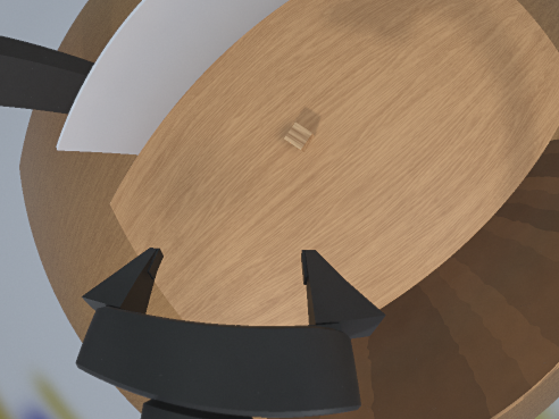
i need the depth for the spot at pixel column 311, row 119 37.5 centimetres
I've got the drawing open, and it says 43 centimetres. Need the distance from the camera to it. 43 centimetres
